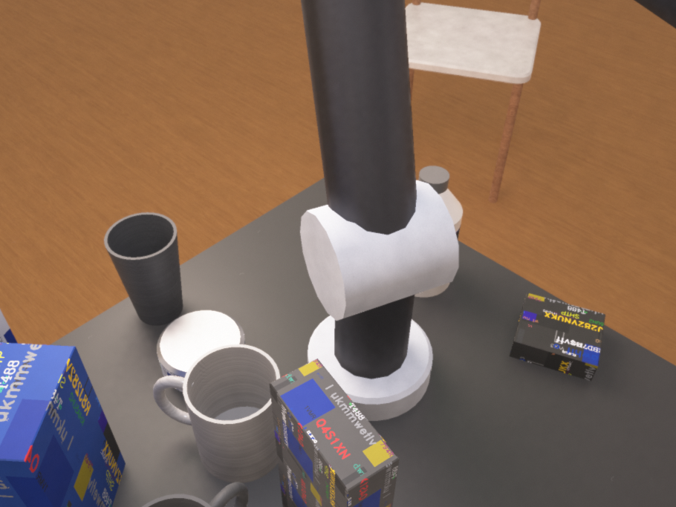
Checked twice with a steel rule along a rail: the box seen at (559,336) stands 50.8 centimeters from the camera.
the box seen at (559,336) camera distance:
50.8 centimeters
